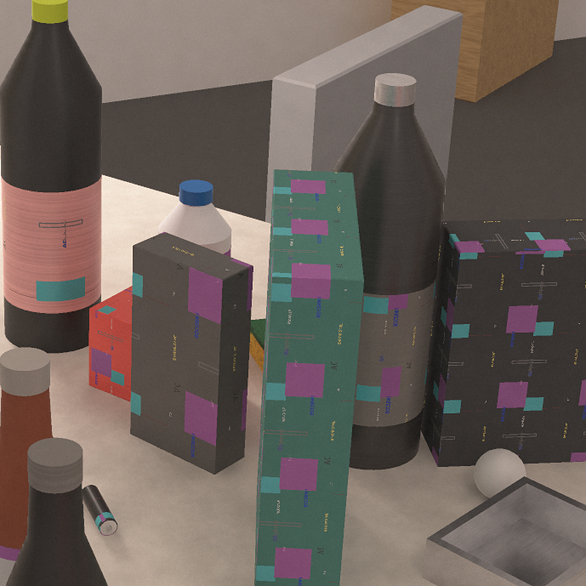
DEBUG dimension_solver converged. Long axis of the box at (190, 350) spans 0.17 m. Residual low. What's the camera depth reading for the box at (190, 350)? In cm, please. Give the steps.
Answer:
True span = 17.0 cm, as given
Edge pixels: (183, 459), (193, 243)
Span in the image = √((193 - 183)² + (459 - 243)²) = 216 px
Focal length ≈ 1690 px
Distance = focal length × true span / span in the image = 1690 × 17.0 / 216 = 133.0 cm
